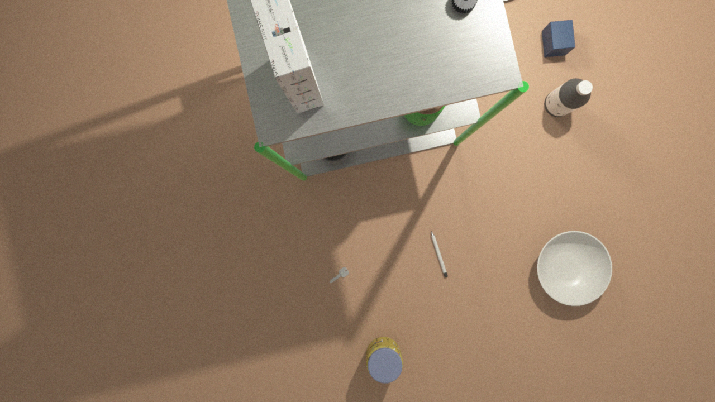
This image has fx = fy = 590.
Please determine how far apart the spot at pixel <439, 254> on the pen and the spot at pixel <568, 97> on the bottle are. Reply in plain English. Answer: I'd say 0.47 m.
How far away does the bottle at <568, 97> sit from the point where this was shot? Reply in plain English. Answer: It's about 1.31 m away.
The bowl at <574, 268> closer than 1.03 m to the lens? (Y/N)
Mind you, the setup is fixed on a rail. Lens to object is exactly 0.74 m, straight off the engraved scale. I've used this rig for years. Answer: Y
